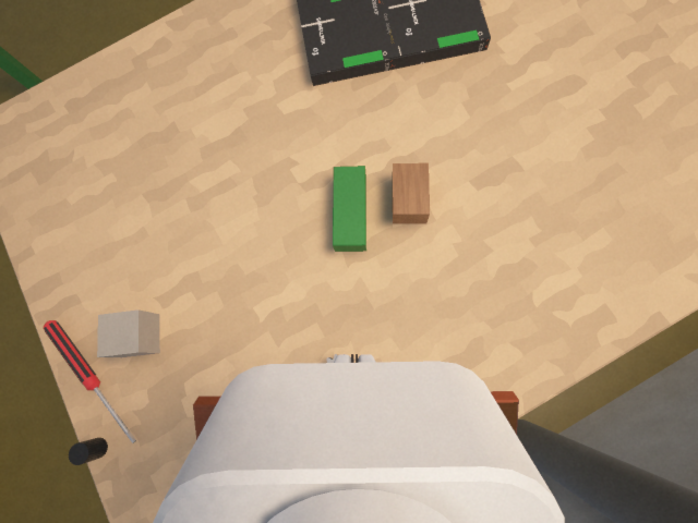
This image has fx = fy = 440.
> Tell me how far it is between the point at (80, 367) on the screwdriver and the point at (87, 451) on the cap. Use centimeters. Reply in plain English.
The point at (80, 367) on the screwdriver and the point at (87, 451) on the cap are 7.1 cm apart.
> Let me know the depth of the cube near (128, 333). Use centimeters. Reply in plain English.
Relative to the camera, the cube near (128, 333) sits at a depth of 35.6 cm.
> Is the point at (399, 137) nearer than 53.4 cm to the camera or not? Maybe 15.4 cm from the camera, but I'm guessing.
yes
